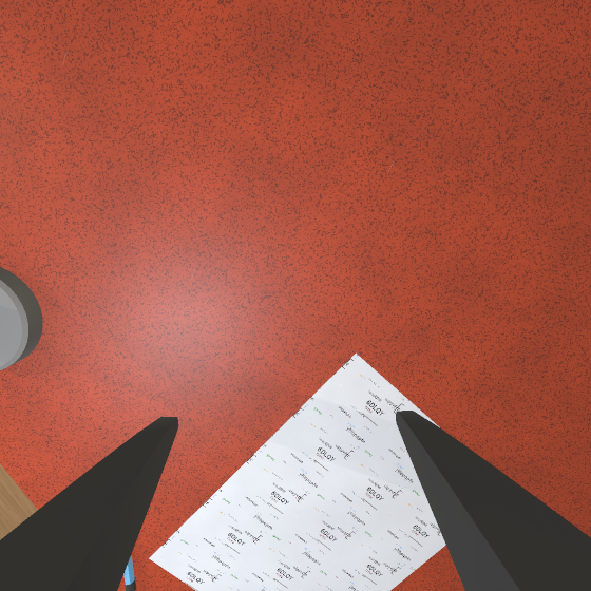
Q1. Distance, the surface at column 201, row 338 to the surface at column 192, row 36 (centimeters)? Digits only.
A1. 22.9

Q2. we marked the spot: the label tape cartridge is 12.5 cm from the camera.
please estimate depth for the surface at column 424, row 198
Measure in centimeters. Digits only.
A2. 28.5

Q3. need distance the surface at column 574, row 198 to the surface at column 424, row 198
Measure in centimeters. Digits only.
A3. 11.9

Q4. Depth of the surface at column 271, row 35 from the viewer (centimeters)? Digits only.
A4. 25.9

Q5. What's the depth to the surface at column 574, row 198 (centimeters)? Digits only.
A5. 28.6

